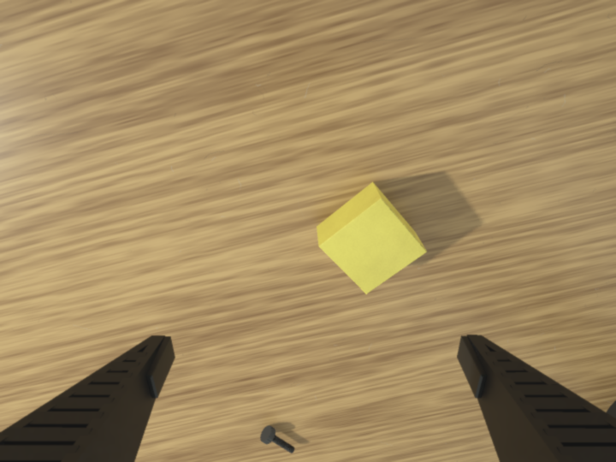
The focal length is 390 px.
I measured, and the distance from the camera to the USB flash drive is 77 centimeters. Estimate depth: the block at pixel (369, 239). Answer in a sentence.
I'd say 23.6 centimeters.
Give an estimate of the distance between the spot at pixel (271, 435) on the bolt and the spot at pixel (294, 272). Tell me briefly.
Straight line: 16.1 centimeters.
